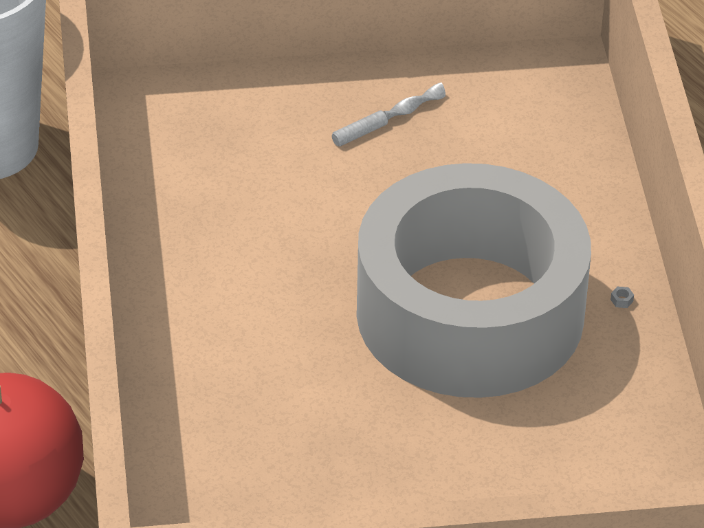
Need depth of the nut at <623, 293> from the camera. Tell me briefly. Close to 1.42 metres.
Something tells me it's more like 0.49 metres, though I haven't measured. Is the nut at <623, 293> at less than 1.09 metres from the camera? no
